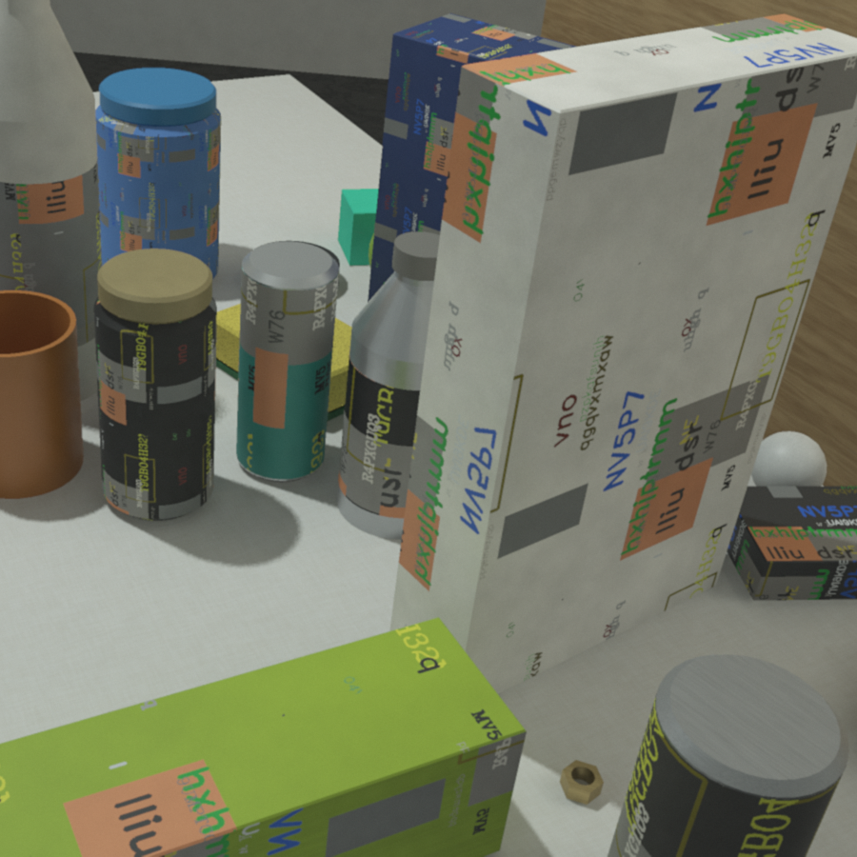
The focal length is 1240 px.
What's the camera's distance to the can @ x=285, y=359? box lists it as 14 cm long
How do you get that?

Real size = 14.0 cm (as stated)
Edges: (274, 481), (292, 242)
Apparent size = sqrt((292 - 274)^2 + (481 - 242)^2) = 240 px
Distance = focal length * real size / apparent size = 1240 * 14.0 / 240 = 72.3 cm
